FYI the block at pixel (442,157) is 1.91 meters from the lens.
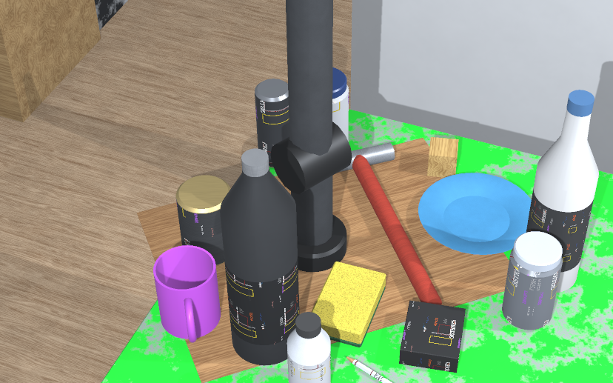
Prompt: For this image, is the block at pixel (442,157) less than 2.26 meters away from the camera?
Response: Yes.

